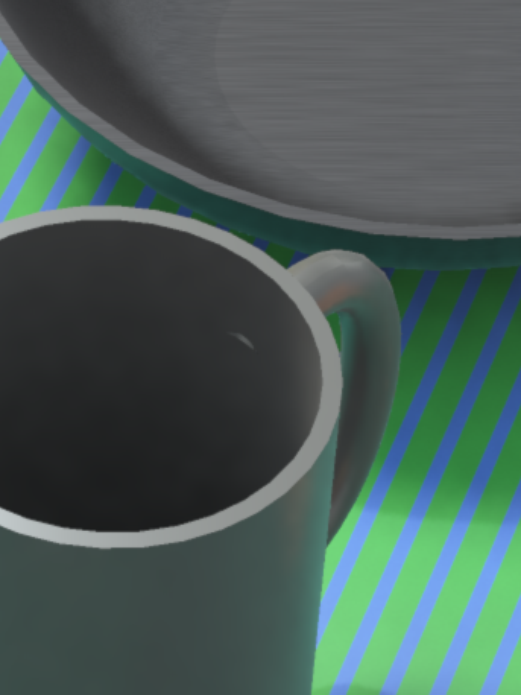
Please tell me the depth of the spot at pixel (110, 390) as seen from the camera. roughly 30.1 inches
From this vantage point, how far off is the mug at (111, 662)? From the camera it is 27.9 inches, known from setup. 27.9 inches
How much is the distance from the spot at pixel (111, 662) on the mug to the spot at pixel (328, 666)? roughly 4.5 inches
